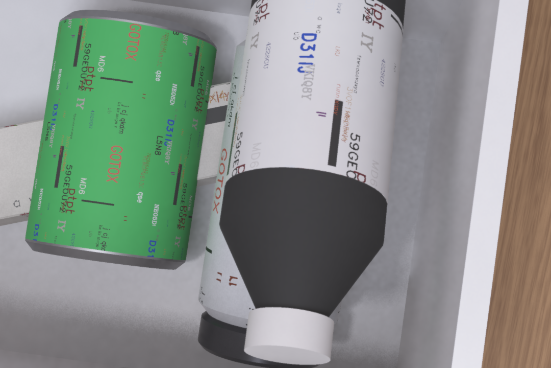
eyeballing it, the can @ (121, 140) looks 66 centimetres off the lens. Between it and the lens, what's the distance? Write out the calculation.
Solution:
True size ≈ 10.9 cm
Edge pixels: (103, 261), (140, 14)
Size in pixels = √((140 - 103)² + (261 - 14)²) = 250 px
Focal length ≈ 1090 px
Depth = focal length × true size / size in pixels = 1090 × 10.9 / 250 = 47.5 cm
